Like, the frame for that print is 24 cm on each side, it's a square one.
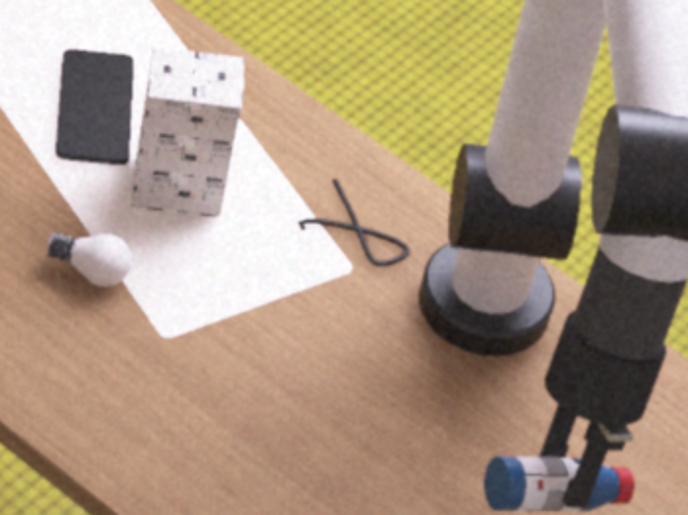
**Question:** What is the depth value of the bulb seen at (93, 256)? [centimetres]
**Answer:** 278

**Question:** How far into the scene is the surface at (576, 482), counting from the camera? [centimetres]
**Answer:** 233

